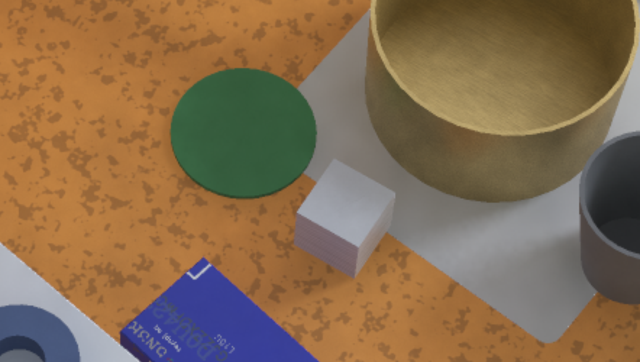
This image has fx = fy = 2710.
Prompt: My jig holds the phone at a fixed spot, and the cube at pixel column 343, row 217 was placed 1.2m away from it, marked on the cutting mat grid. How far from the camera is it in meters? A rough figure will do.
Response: It's 1.2m away.

